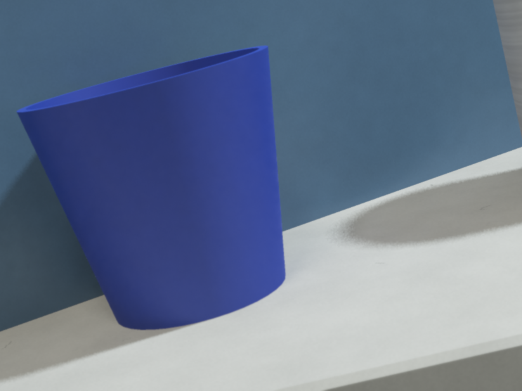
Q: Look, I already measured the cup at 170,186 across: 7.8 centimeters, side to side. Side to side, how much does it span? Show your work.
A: Actual size = 7.8 cm (from the question)
No estimate is needed, so the answer is 7.8 cm.
